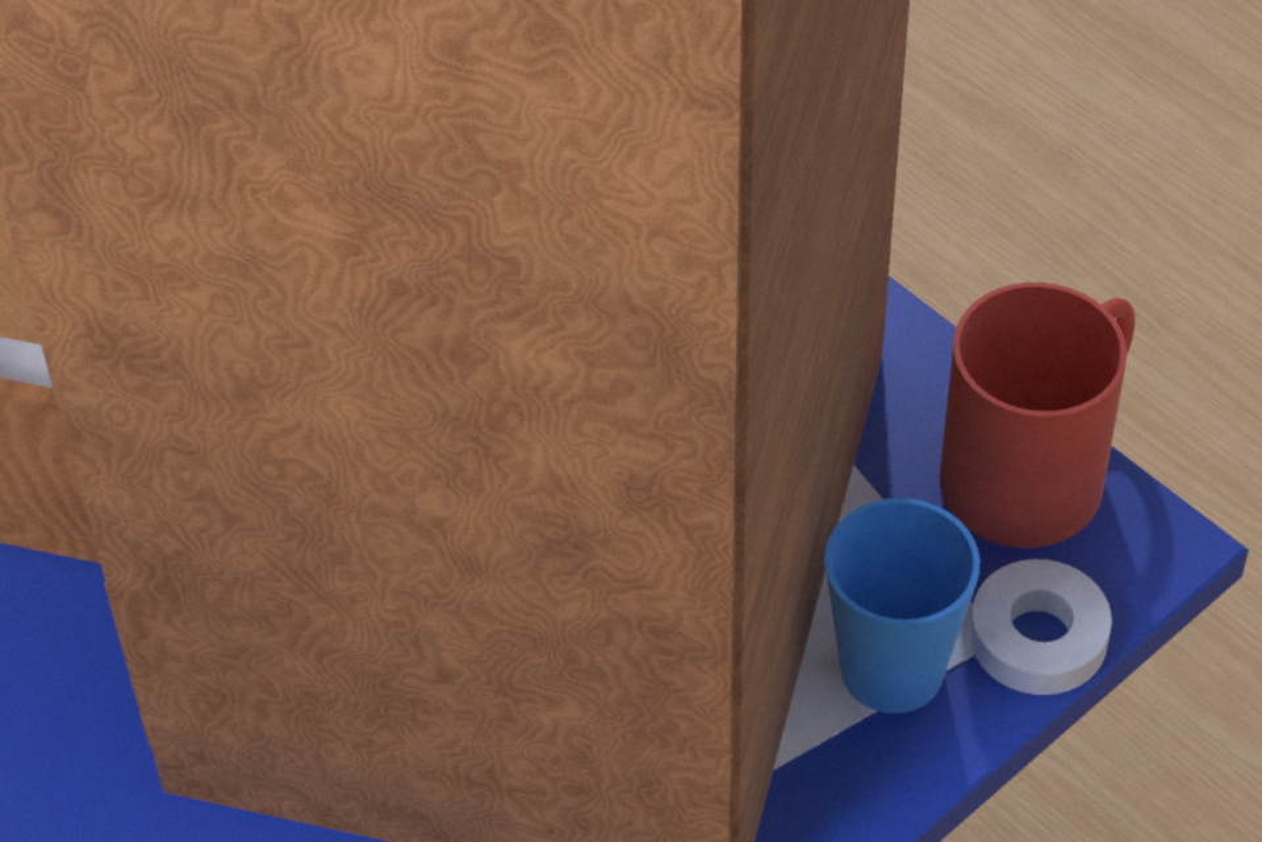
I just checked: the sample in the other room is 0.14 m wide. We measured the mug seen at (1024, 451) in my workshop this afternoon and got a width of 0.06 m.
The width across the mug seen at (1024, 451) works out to 0.06 m.
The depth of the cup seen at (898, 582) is 1.08 m.
